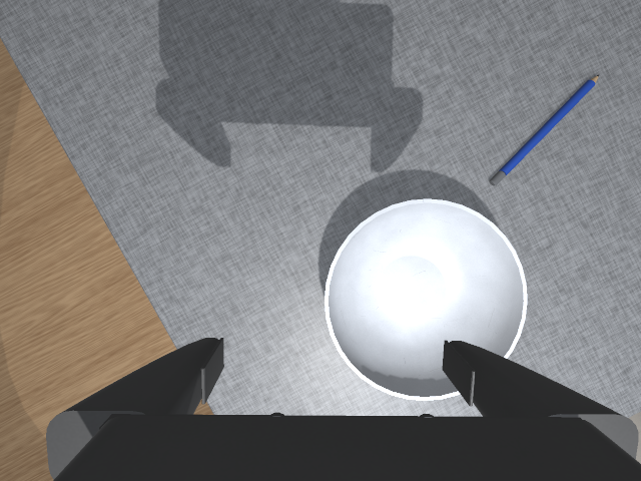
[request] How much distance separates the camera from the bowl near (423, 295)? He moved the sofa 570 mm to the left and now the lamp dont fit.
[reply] Approximately 309 mm.
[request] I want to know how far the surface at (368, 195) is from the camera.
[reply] Approximately 309 mm.
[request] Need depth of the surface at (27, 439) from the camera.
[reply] Approximately 1184 mm.
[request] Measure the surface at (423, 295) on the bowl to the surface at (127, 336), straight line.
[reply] Approximately 1169 mm.
